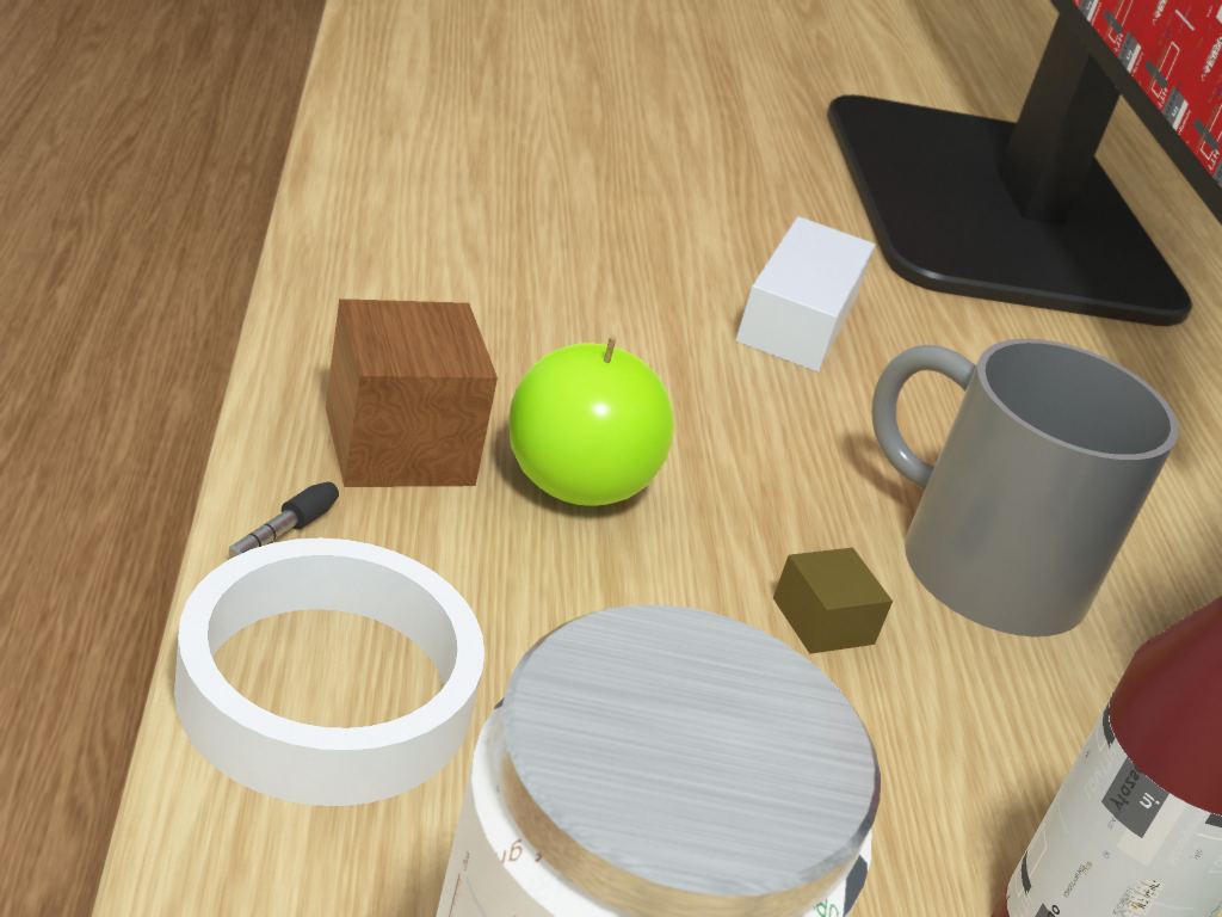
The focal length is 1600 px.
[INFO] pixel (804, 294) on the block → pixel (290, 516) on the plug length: 0.272m.
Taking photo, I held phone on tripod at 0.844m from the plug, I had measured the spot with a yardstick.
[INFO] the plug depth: 0.844m.
